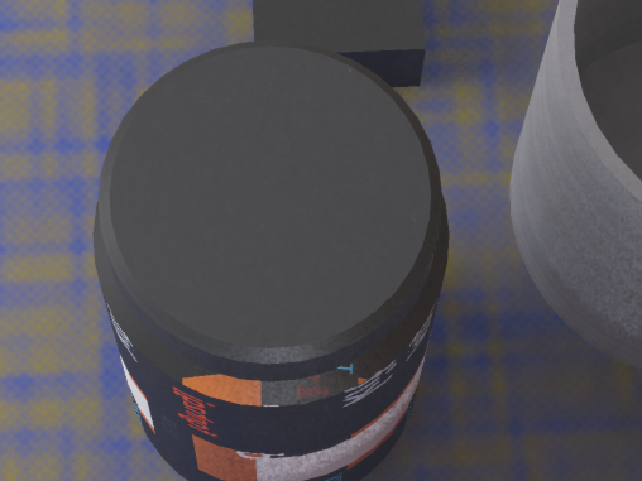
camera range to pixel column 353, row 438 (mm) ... 382
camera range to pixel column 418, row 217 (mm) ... 333
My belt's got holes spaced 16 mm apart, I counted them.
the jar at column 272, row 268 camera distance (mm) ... 329
